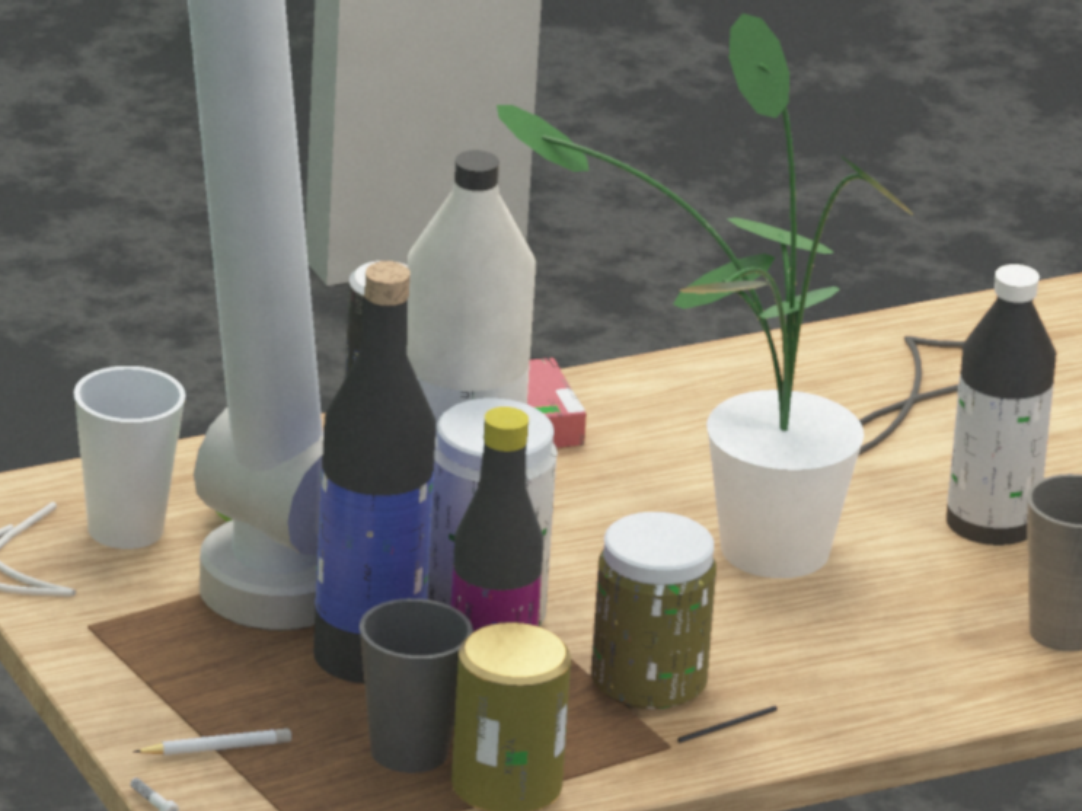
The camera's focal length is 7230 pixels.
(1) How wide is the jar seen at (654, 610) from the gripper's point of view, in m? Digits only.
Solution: 0.08
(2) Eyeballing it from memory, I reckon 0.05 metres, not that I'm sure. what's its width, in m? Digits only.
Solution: 0.08
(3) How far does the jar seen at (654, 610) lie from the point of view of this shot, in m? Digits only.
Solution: 4.88
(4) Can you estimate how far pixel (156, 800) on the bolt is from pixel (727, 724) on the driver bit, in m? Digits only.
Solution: 0.41
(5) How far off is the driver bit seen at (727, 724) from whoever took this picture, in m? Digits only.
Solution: 4.91
